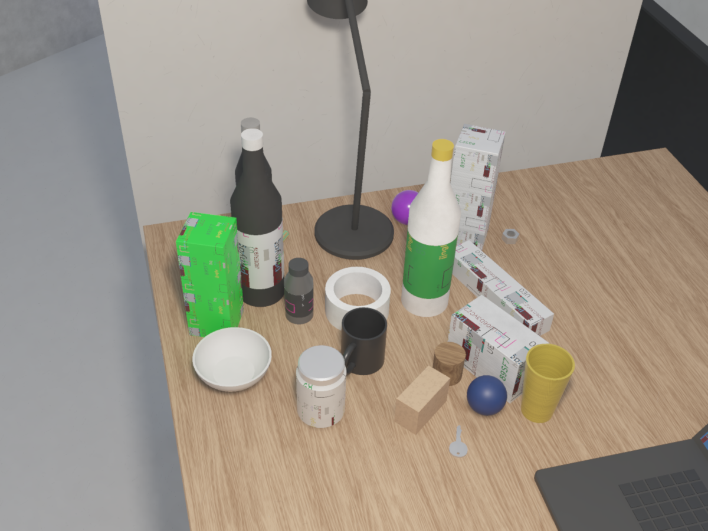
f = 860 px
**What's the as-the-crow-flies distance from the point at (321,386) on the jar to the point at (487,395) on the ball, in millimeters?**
232 mm

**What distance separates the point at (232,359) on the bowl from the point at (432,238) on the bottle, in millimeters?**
346 mm

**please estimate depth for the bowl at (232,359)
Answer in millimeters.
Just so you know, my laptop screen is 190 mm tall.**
1273 mm

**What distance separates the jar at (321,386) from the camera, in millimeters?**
1129 mm

